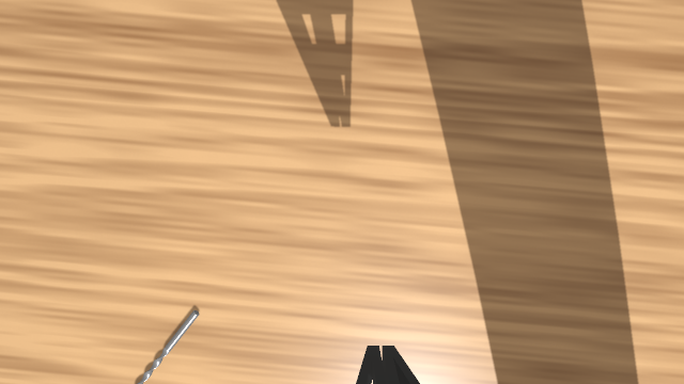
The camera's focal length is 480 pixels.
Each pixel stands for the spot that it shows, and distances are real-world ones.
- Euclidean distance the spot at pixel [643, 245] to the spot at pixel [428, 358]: 10.8 centimetres.
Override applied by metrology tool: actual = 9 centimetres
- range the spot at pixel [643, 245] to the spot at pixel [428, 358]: 9 centimetres.
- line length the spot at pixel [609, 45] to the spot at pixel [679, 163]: 5 centimetres.
